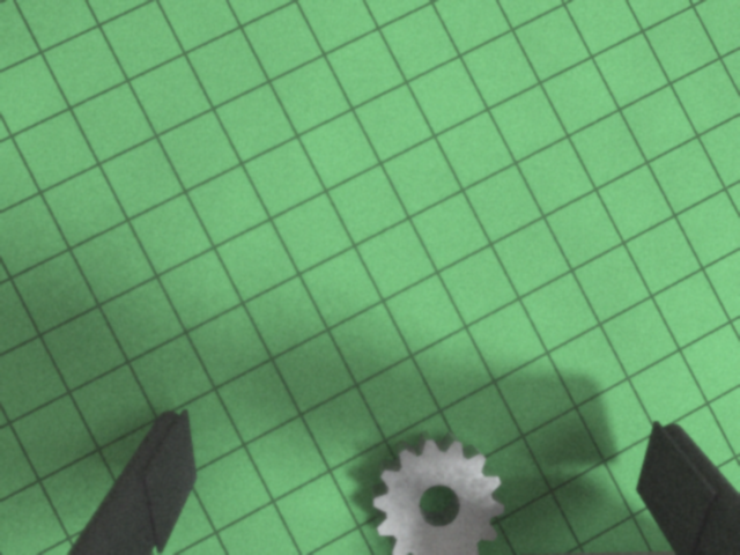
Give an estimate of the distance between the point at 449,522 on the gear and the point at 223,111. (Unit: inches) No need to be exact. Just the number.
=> 4
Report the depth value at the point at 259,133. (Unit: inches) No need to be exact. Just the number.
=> 5
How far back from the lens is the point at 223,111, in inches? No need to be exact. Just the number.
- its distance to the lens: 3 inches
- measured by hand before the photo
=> 3
